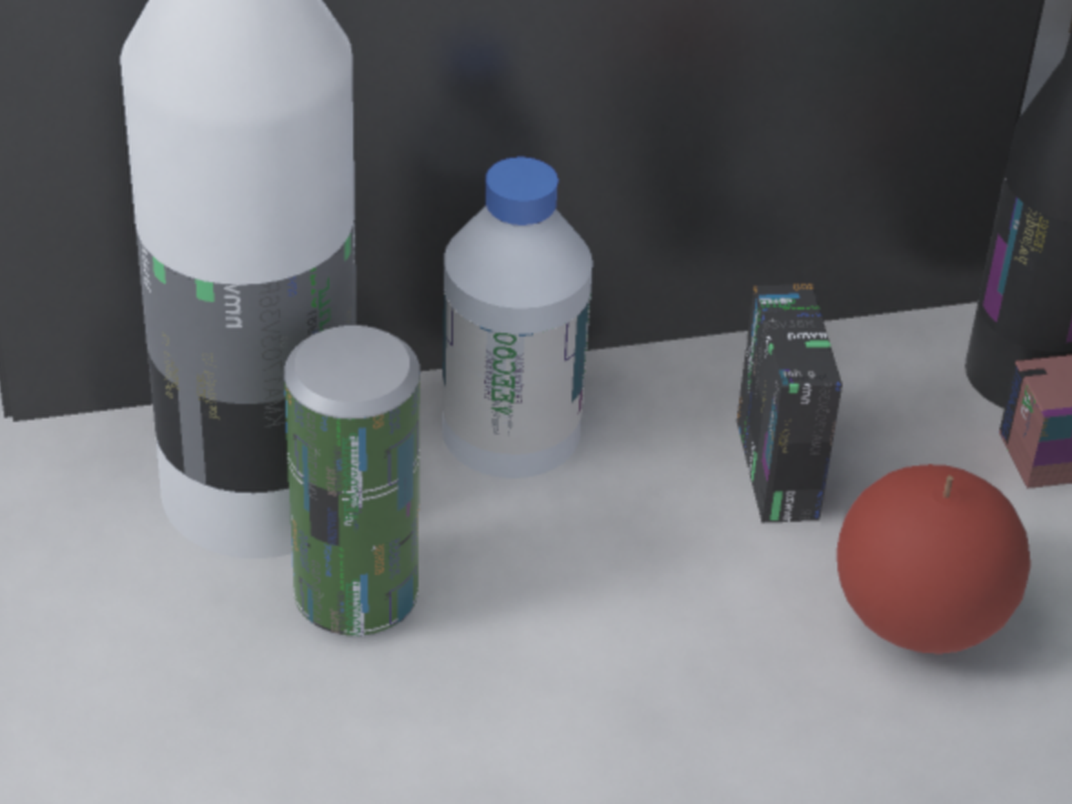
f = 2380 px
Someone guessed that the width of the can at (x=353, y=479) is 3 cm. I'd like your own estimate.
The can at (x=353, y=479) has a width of 5.1 cm.
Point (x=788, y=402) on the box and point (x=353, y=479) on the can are 19.7 cm apart.
